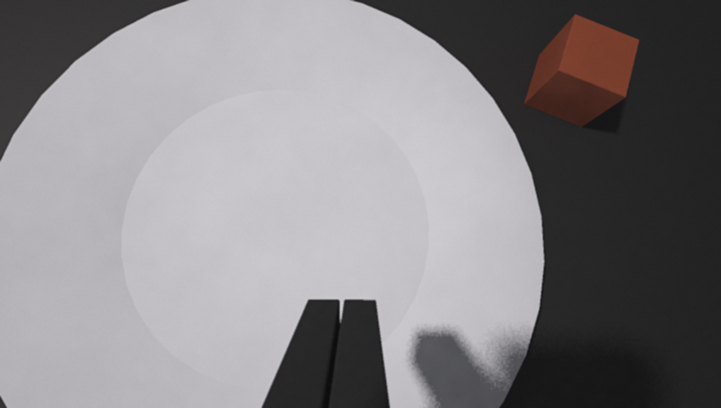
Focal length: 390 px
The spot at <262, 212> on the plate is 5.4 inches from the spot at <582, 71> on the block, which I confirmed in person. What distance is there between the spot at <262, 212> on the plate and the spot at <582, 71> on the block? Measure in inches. 5.4 inches
